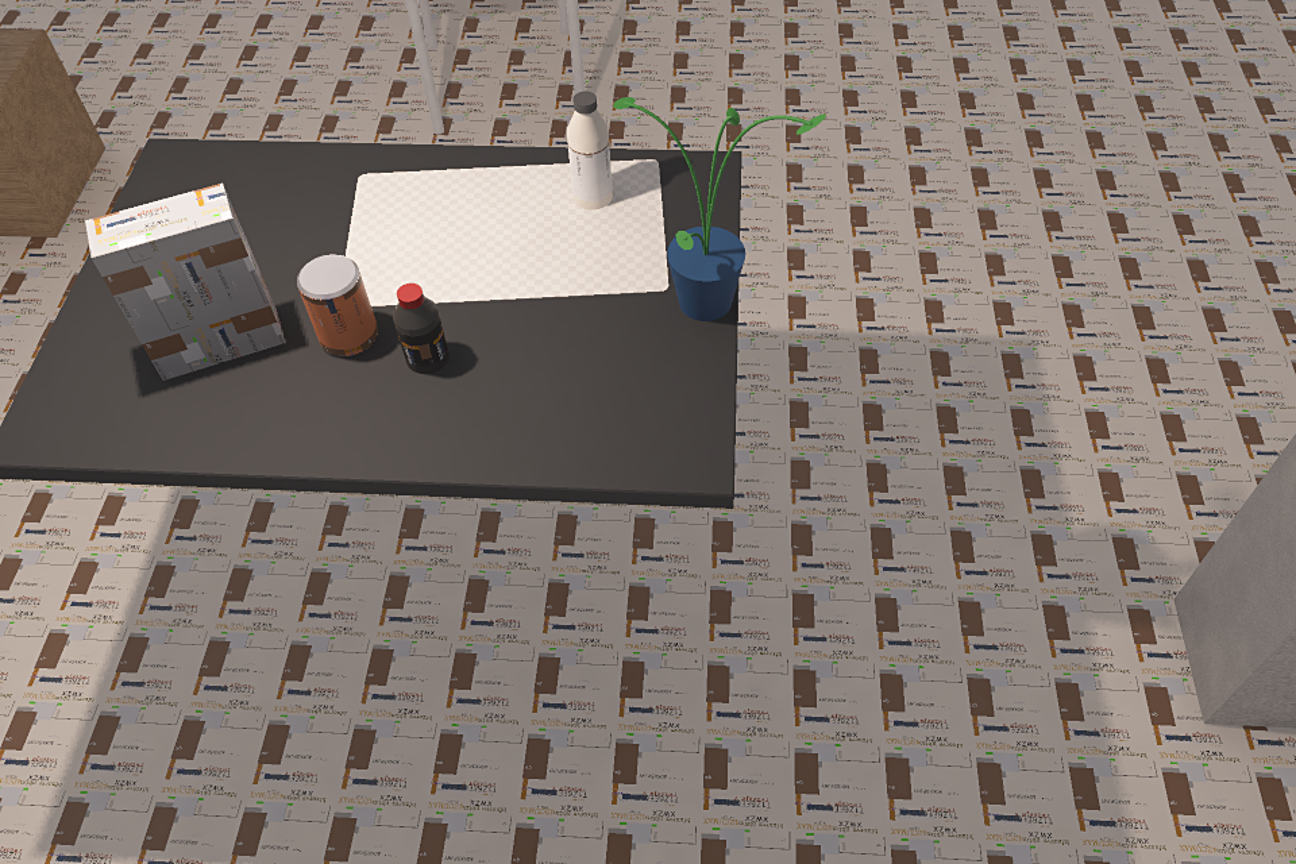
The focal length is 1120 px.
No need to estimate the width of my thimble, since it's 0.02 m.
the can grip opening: 0.07 m
